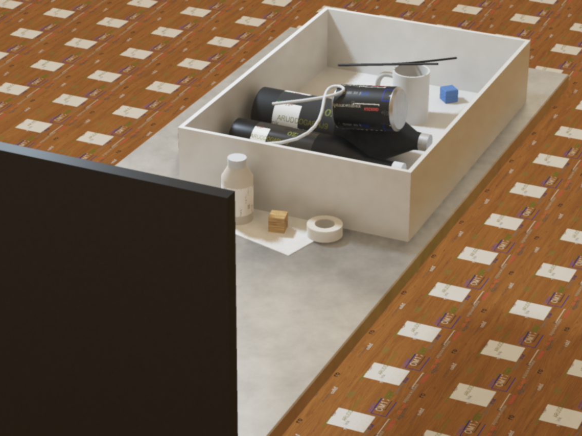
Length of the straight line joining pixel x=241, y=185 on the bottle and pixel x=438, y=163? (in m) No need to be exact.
Approx. 0.3 m.

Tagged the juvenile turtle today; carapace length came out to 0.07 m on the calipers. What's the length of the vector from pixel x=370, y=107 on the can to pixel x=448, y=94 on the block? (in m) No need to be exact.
Approx. 0.4 m.

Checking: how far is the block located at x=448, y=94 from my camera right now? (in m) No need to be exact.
Approx. 3.3 m.

